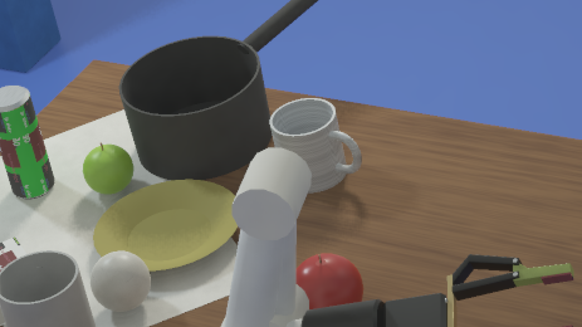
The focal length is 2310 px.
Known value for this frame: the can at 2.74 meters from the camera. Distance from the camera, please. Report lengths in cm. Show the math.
Depth = 274.0 cm (given)
Answer: 274.0 cm
